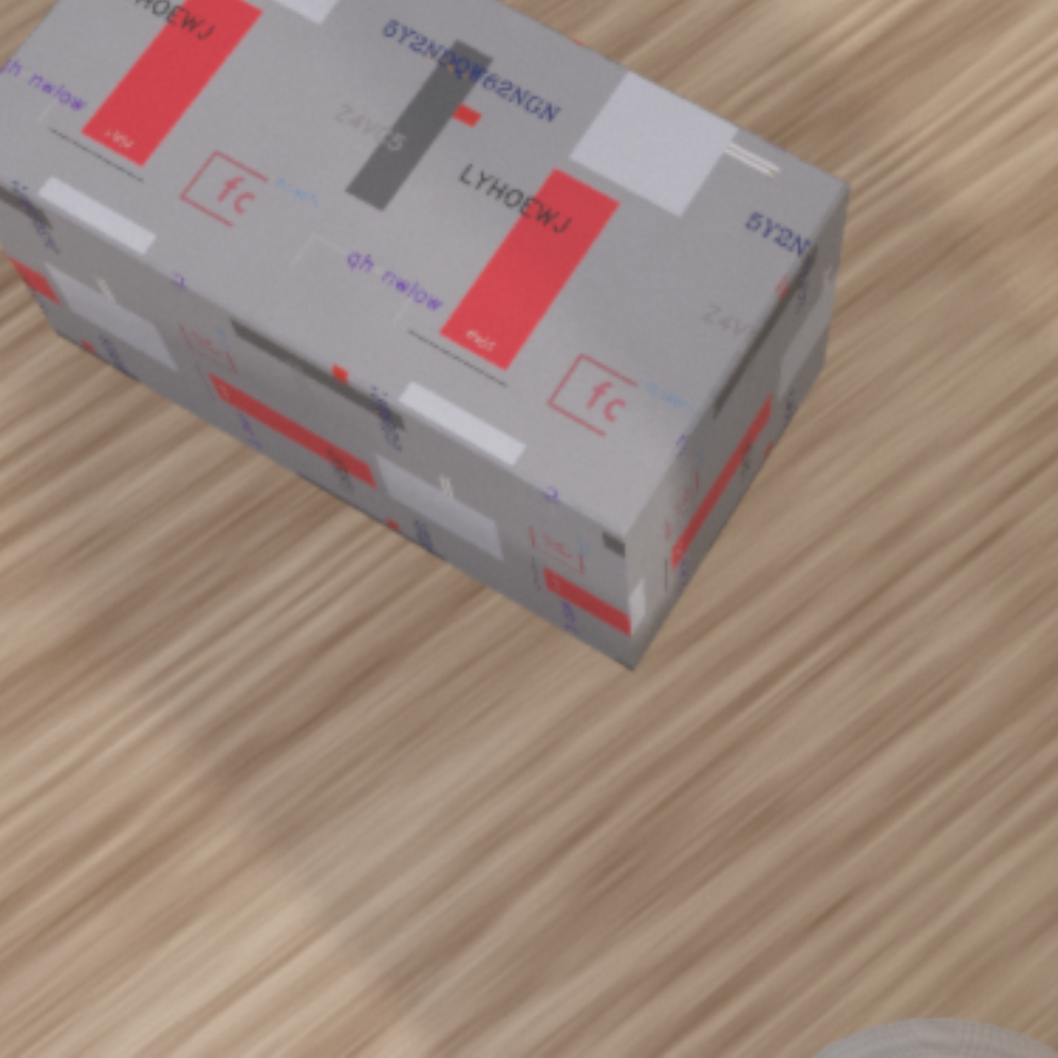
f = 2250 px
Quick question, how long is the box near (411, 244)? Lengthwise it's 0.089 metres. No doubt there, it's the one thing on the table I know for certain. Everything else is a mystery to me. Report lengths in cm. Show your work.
Actual size = 8.9 cm (from the question)
No estimate is needed, so the answer is 8.9 cm.
